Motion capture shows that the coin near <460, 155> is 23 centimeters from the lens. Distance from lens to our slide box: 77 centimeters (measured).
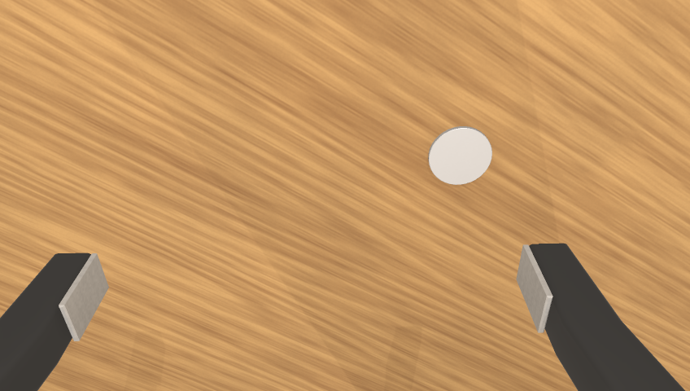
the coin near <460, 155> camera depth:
23 centimeters
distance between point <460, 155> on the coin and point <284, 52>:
9 centimeters
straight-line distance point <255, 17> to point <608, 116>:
15 centimeters
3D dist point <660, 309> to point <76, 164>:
30 centimeters
